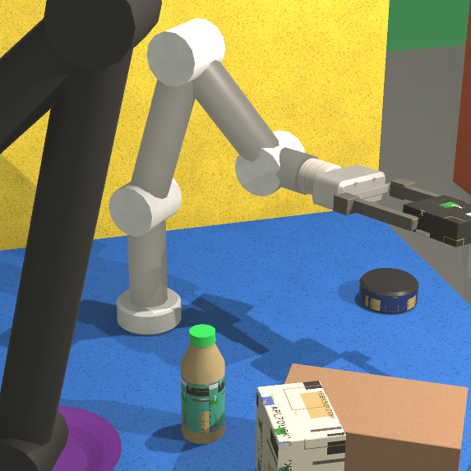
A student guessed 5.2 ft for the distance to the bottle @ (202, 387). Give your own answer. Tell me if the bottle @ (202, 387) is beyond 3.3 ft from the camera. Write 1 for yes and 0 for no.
1
